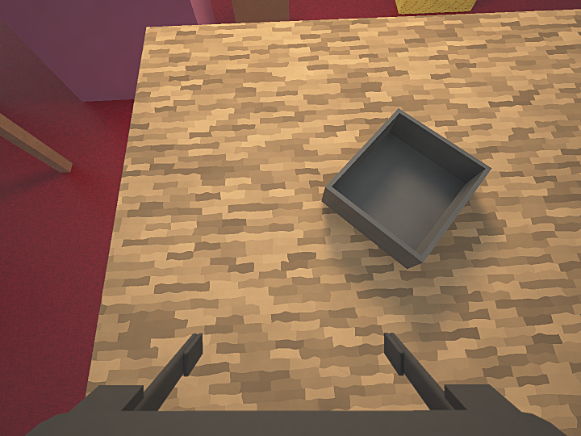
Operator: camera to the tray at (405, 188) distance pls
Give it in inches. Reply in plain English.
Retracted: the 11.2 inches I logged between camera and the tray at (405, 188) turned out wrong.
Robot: Approximately 15.6 inches.
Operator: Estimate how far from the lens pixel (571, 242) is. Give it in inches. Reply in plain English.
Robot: Around 14.7 inches.
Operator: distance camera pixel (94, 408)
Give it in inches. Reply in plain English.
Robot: 2.8 inches.
